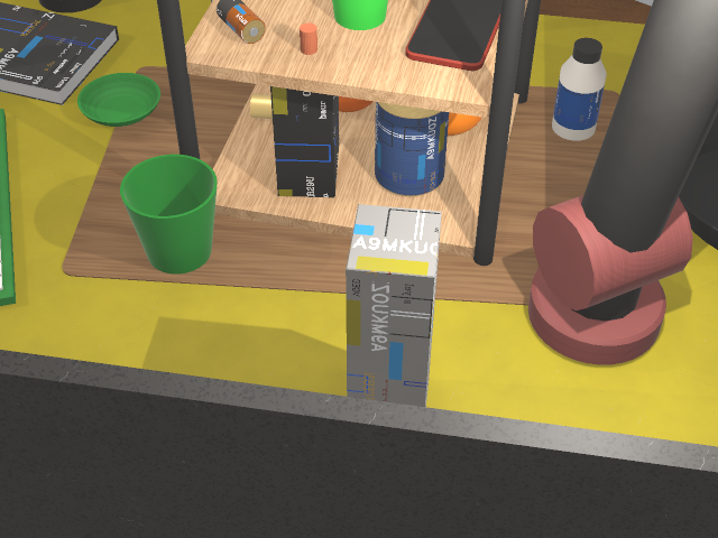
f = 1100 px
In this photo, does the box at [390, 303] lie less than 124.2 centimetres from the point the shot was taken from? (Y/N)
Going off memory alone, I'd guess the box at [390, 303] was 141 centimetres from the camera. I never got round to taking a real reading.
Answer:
Y
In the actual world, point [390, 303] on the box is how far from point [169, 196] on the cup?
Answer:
About 36.6 centimetres, straight-line.
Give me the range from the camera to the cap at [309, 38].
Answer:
Depth: 100.4 centimetres.
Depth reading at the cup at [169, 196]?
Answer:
Looks like 109.8 centimetres.
